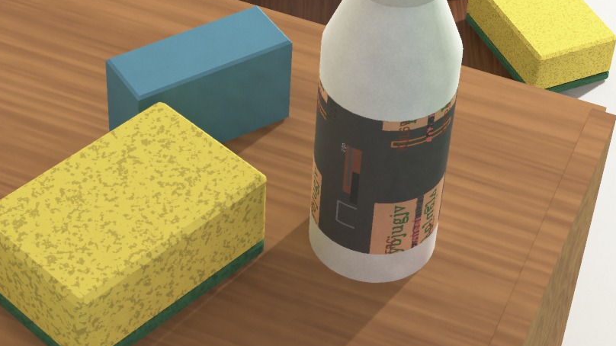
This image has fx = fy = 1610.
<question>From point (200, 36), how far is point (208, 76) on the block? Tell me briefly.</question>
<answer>Roughly 2.1 cm in a straight line.</answer>
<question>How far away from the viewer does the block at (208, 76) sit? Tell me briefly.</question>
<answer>Close to 60 cm.</answer>
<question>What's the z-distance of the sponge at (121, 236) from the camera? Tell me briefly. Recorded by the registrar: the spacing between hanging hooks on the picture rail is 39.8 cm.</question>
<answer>The depth is 53.8 cm.</answer>
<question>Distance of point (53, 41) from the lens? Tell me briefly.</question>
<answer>Close to 67 cm.</answer>
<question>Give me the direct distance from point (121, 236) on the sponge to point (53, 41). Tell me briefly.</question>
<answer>~15.8 cm</answer>
